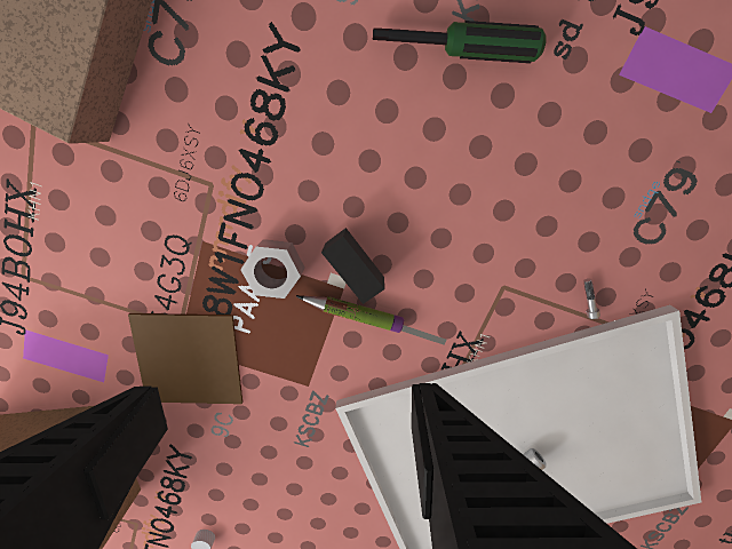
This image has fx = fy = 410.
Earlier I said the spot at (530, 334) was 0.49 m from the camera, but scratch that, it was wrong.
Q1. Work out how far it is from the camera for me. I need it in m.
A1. 0.337

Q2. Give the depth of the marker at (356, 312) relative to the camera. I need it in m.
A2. 0.32

